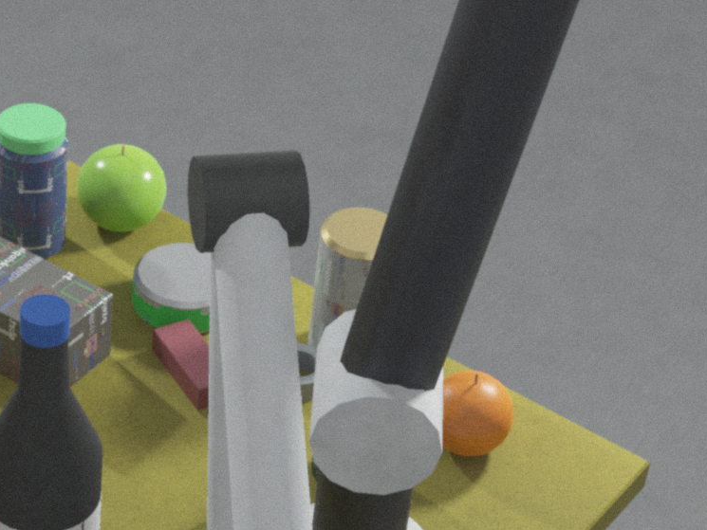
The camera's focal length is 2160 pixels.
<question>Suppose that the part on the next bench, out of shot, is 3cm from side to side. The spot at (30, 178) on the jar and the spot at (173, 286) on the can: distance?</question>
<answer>15cm</answer>
